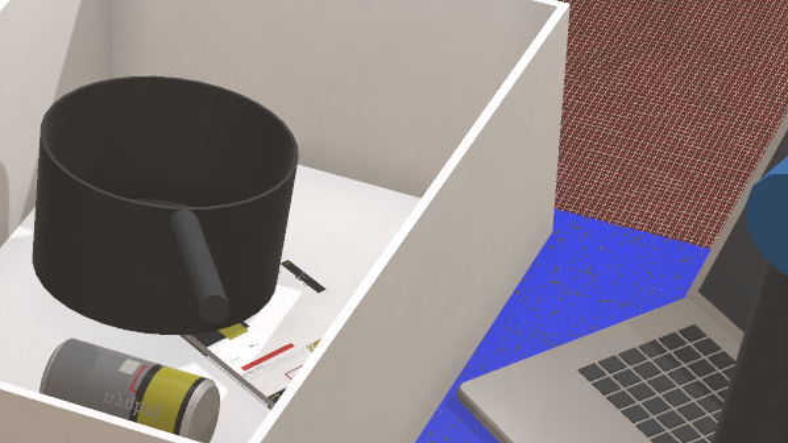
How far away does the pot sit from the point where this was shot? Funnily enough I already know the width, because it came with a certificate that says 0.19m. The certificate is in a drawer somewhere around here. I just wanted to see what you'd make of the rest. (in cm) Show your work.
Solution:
Real span = 19.0 cm (as stated)
Opposite edges: (36, 193), (287, 218)
Span in the image = √((287 - 36)² + (218 - 193)²) = 252 px
Focal length ≈ 3460 px
Depth = focal length × real span / span in the image = 3460 × 19.0 / 252 = 260.9 cm
